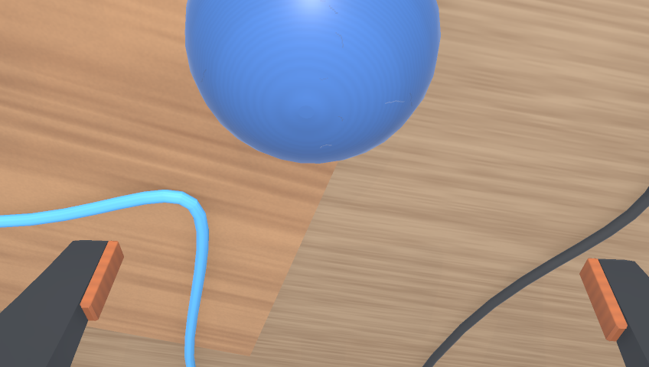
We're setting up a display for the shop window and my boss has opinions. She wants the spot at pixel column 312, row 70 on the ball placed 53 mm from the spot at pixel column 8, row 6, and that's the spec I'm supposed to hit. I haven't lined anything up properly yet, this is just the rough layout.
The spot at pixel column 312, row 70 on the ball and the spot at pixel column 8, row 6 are 74 mm apart.
